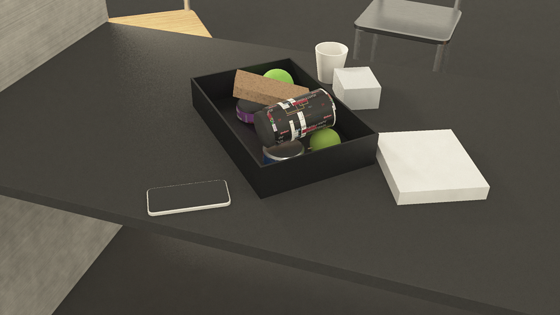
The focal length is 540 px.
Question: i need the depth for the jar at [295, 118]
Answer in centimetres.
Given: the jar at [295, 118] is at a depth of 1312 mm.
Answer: 131.2 centimetres

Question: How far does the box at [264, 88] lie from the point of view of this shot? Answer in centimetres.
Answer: 145.8 centimetres

